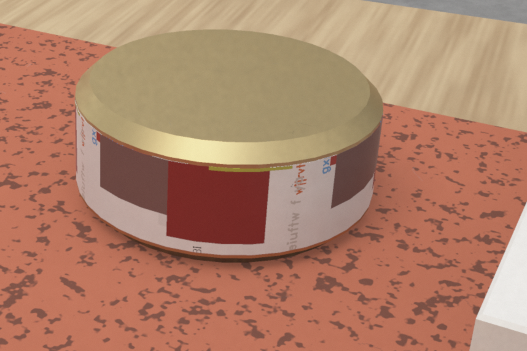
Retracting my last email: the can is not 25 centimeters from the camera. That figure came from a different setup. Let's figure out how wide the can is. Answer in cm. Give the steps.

Distance ~ 27.6 cm
Endpoints: (75, 146), (378, 146)
Size in pixels = 378 - 75 = 303 px
Focal length ~ 1030 px
True size = distance * size in pixels / focal length = 27.6 * 303 / 1030 = 8.1 cm
